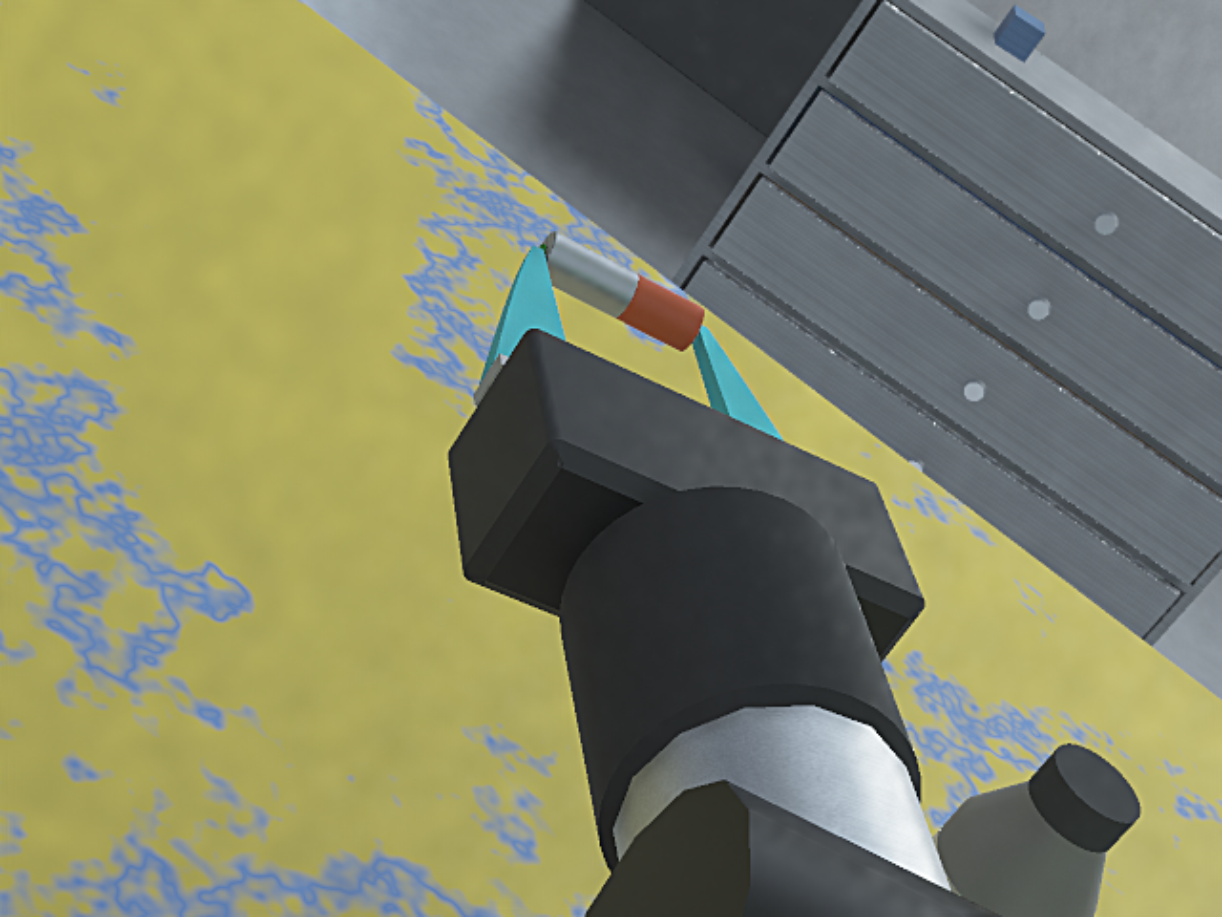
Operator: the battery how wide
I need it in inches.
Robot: 0.5 inches
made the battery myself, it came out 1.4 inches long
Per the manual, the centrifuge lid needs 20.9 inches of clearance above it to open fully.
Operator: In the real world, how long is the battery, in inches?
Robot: 1.4 inches
